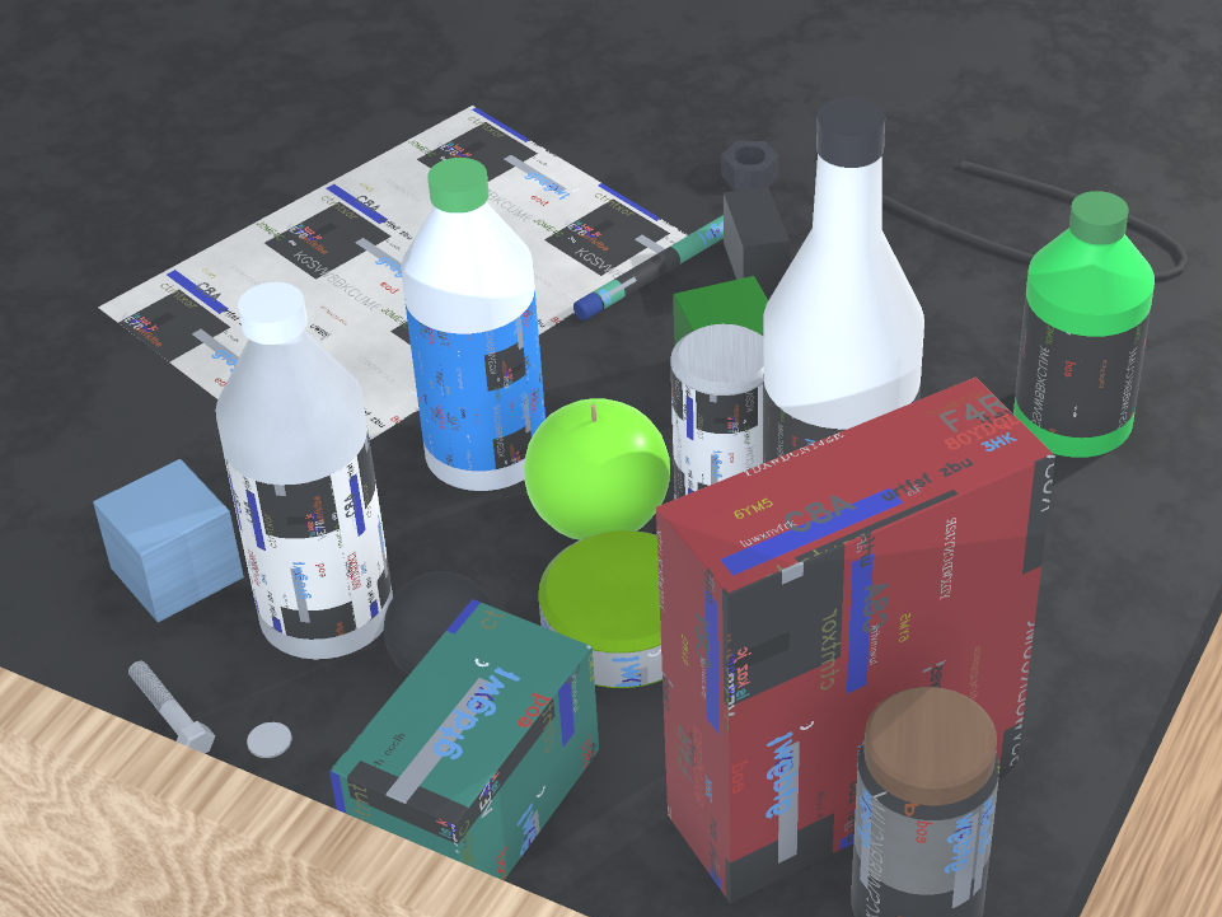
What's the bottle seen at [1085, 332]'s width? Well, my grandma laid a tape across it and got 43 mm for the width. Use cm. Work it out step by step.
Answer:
Physical size ≈ 4.3 cm (your figure)
No estimate is needed, so the answer is 4.3 cm.
